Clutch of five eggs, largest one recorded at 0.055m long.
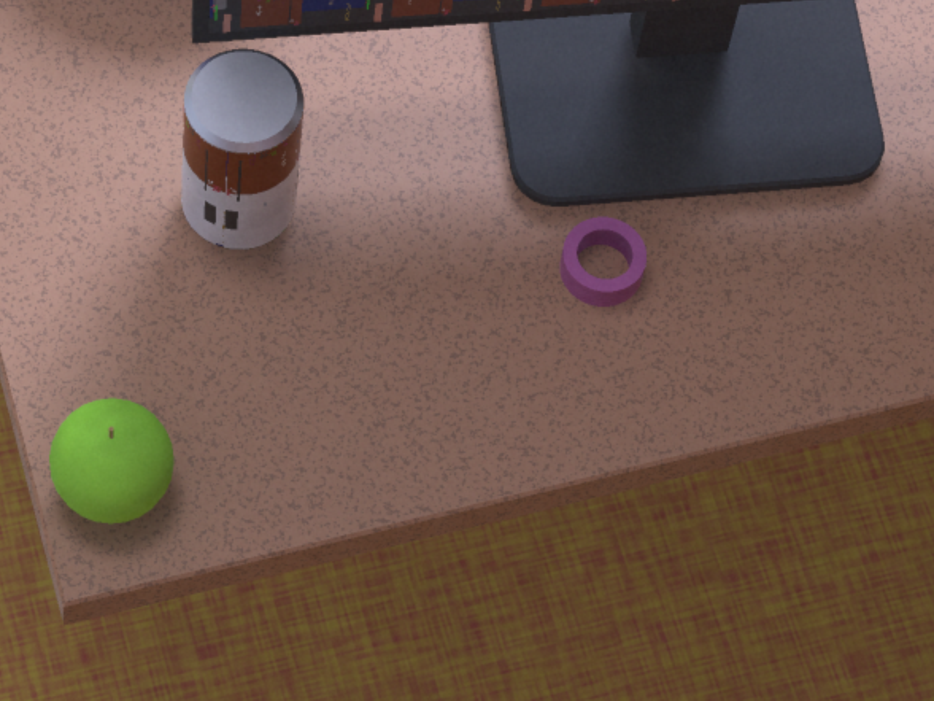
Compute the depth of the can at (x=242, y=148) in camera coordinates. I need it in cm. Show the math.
Actual span ≈ 6.4 cm
Edge pixels: (182, 147), (298, 150)
Span in pixels = √((298 - 182)² + (150 - 147)²) = 116 px
Focal length ≈ 3780 px
Depth = focal length · actual span / span in pixels = 3780 · 6.4 / 116 = 208.6 cm
